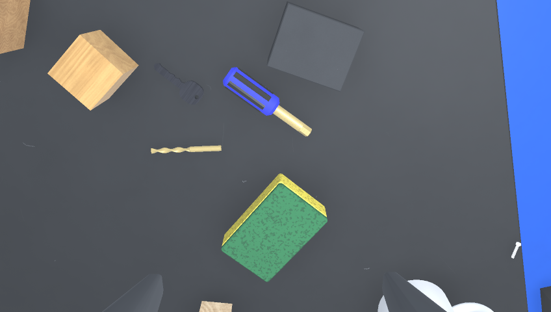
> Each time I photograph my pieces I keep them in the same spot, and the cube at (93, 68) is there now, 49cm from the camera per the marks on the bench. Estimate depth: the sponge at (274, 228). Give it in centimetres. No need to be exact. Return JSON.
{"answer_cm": 58}
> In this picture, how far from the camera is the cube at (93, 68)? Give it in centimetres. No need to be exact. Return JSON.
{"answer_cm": 49}
